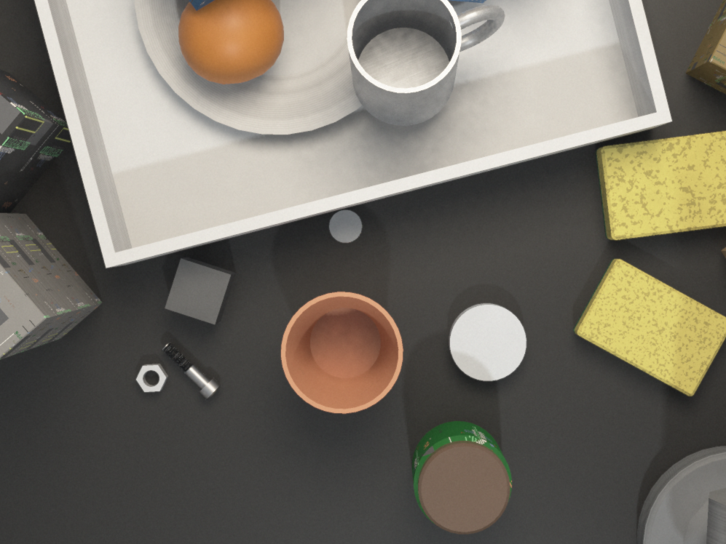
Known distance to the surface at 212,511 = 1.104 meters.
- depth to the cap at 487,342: 1.077 meters
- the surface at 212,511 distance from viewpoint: 1.104 meters
